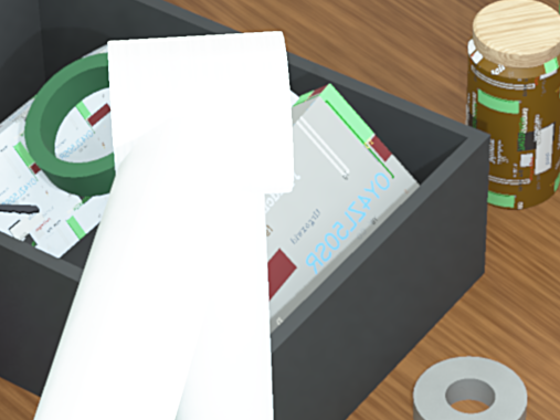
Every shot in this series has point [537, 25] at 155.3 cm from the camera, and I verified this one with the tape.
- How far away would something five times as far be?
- 776.5 cm
